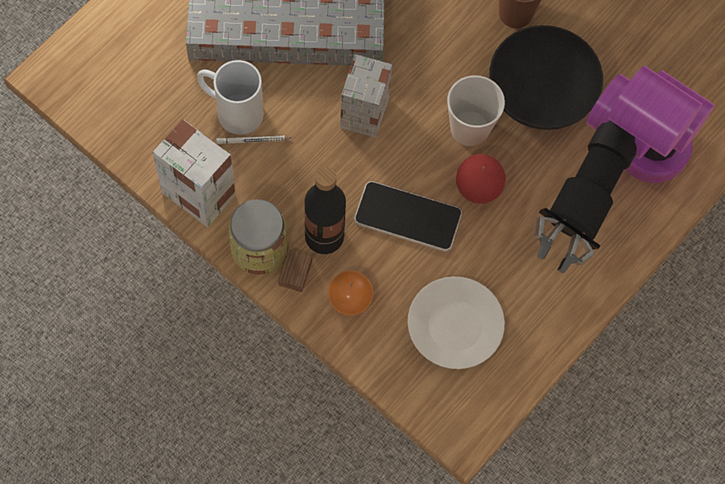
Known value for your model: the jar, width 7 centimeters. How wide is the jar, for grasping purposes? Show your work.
True size = 7.0 cm (given)
No estimate is needed, so the answer is 7.0 cm.
